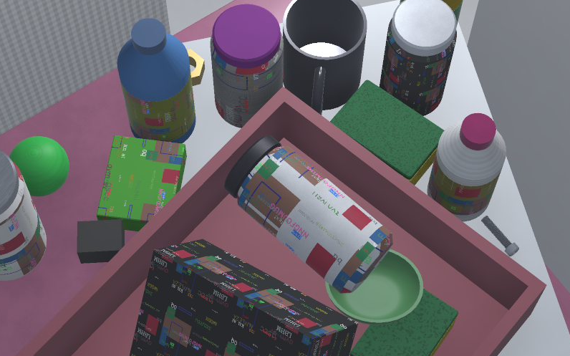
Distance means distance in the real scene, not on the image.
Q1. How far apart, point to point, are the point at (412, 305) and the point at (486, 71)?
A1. Approximately 807 mm.

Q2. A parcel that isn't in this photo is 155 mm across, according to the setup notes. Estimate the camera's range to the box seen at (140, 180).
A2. 1179 mm or so.

